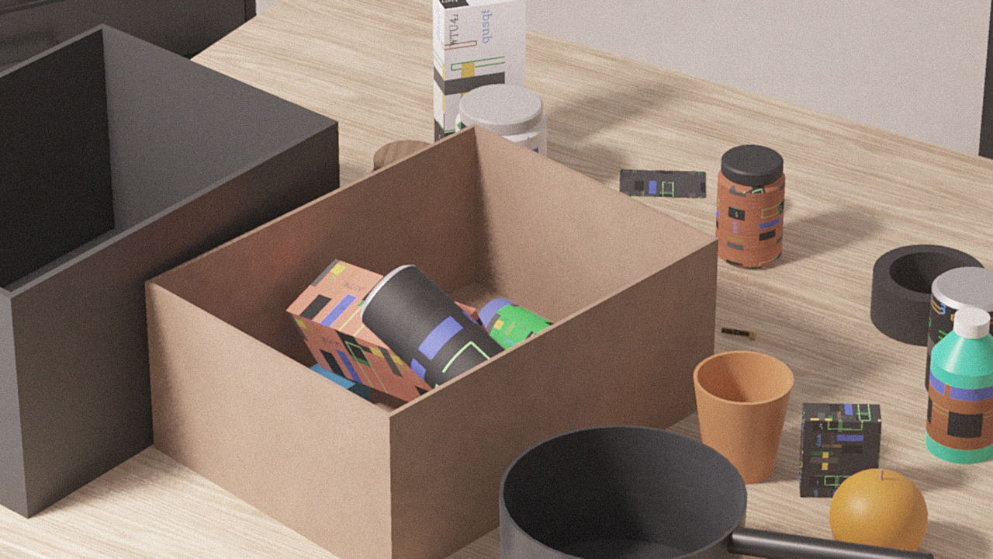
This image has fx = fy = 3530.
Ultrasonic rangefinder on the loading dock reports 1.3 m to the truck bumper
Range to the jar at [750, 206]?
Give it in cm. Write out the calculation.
Real span ≈ 6.3 cm
Opposite edges: (717, 204), (783, 208)
Span in pixels = √((783 − 717)² + (208 − 204)²) = 66 px
Distance from the camera = focal length × real span ÷ span in pixels = 3530 × 6.3 ÷ 66 = 337.0 cm
